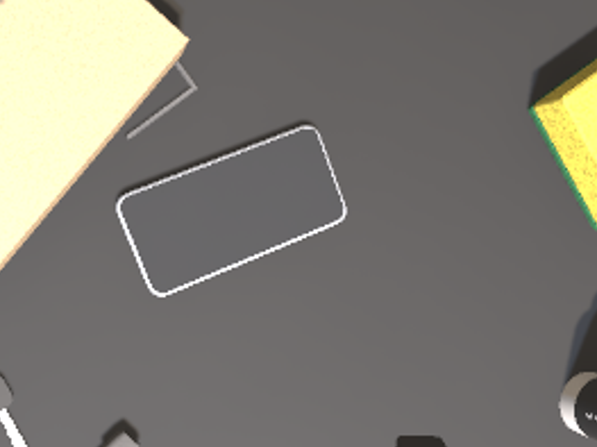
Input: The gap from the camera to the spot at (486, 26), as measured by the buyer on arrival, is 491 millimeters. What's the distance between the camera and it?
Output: 491 millimeters
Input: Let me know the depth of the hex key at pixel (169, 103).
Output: approximately 410 millimeters
